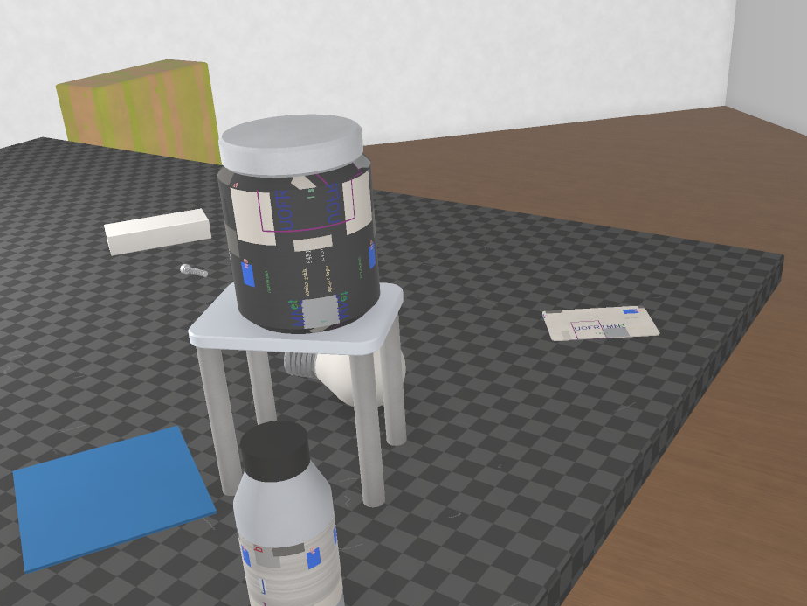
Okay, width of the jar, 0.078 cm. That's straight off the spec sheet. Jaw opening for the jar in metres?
0.078 cm can't be right. It looks like about 0.078 metres.

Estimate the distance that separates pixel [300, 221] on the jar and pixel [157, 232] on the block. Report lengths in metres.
0.519 metres

